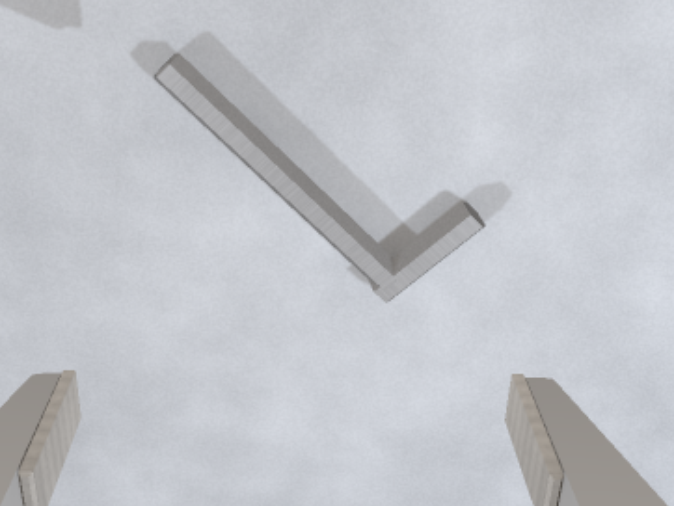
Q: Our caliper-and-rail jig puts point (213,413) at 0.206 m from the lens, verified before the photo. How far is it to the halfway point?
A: 0.103 m
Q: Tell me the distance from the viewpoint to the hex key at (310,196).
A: ~0.17 m
